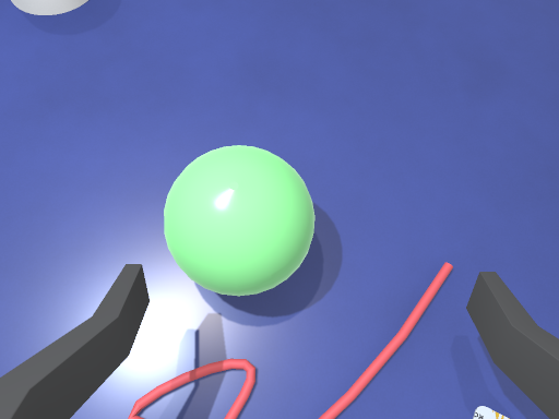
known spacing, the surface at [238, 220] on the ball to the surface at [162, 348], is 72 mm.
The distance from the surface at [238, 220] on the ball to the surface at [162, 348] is 72 mm.
